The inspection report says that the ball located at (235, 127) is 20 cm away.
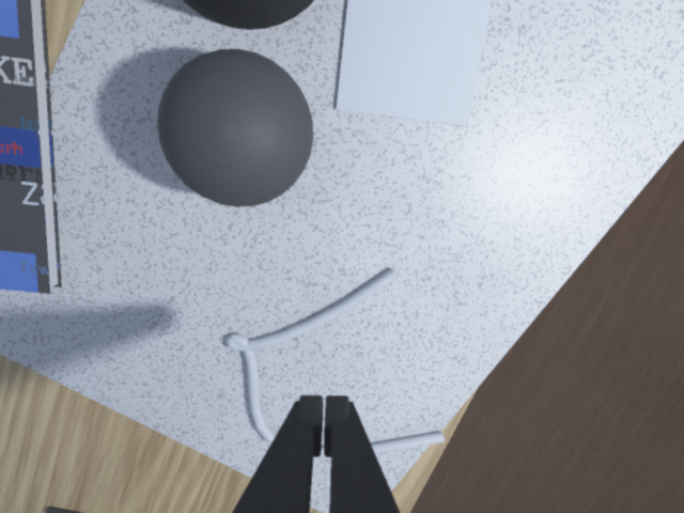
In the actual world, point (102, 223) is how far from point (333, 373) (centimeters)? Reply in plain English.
I get 20.3 cm.
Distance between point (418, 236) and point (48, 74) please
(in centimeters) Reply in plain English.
Straight line: 26.6 cm.
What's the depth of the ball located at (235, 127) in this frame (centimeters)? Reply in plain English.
20 cm, as you mentioned.
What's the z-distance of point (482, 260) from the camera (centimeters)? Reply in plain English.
The camera is 31.4 cm from point (482, 260).
